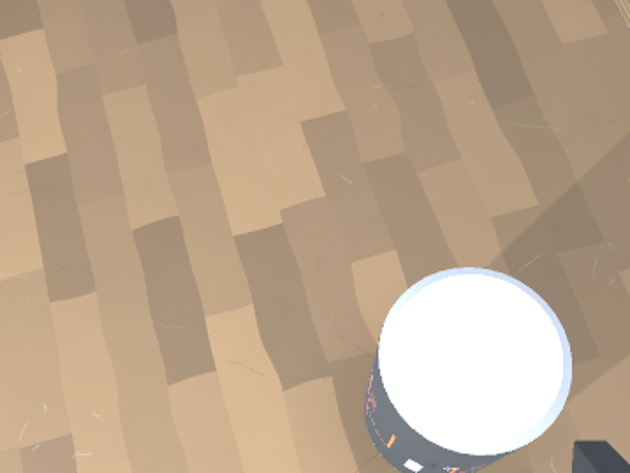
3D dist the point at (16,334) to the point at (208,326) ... 10 cm.
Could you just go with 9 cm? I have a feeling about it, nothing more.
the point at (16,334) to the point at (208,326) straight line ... 10 cm.
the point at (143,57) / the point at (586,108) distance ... 25.4 cm.
